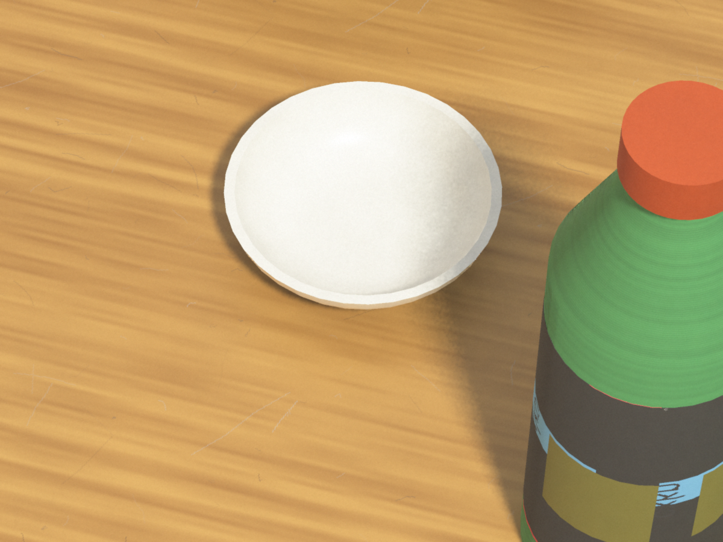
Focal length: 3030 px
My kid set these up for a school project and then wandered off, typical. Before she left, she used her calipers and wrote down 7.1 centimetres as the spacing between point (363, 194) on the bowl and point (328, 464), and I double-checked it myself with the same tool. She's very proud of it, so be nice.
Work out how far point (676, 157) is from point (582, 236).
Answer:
approximately 3.3 centimetres
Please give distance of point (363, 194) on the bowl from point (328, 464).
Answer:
7.1 centimetres
